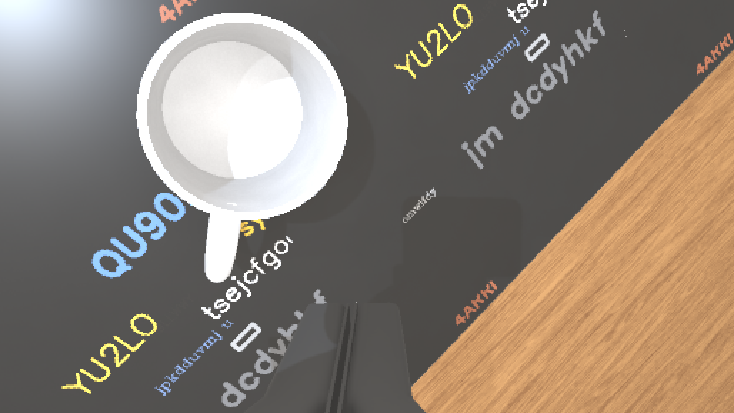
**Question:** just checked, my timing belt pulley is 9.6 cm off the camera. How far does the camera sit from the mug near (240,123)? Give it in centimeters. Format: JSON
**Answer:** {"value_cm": 26.6}

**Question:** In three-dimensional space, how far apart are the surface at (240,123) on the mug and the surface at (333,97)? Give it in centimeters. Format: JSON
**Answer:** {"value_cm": 8.2}

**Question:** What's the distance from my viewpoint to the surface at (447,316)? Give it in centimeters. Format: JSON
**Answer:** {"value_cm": 33.3}

